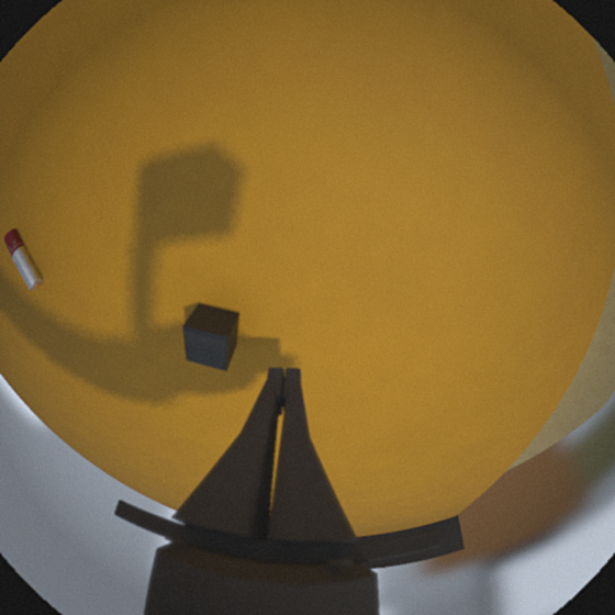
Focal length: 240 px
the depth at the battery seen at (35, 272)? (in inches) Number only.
3.7
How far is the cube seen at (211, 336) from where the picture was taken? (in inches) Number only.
3.7
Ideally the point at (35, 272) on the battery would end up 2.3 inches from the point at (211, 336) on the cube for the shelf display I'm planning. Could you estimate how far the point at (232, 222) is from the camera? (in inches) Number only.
3.5
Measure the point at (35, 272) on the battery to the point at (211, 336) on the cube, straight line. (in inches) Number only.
6.3
